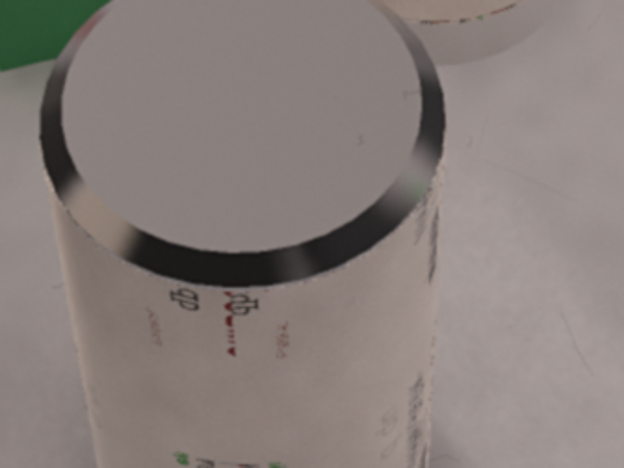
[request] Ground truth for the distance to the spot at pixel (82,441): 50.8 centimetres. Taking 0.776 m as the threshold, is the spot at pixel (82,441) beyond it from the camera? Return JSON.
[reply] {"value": false}
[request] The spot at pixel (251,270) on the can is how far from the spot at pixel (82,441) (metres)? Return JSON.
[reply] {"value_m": 0.131}
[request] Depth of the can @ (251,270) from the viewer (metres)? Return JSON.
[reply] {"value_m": 0.388}
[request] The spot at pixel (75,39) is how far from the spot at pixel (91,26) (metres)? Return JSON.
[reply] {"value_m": 0.004}
